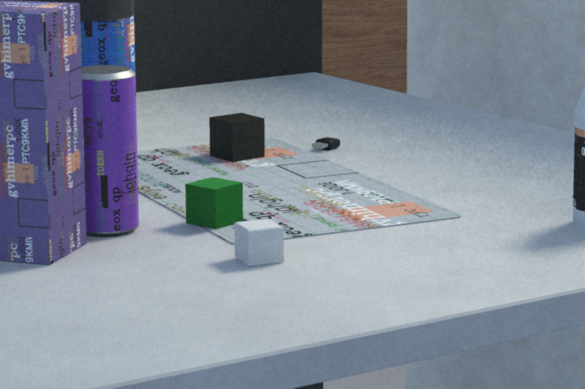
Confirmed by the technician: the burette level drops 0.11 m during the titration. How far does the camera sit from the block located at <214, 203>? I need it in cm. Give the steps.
True size ≈ 4.7 cm
Endpoints: (186, 203), (242, 203)
Size in the image = 242 − 186 = 56 px
Focal length ≈ 1910 px
Depth = focal length × true size / size in the image = 1910 × 4.7 / 56 = 160.3 cm
